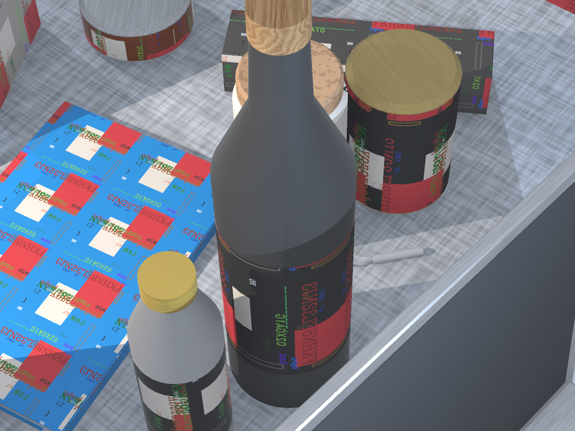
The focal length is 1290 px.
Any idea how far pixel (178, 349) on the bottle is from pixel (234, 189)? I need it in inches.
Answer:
3.7 in.
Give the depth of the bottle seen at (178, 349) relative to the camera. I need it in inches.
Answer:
26.5 in.
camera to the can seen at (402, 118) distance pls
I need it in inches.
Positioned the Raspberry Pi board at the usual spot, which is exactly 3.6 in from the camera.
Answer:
31.4 in.
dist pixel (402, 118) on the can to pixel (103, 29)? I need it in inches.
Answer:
10.5 in.
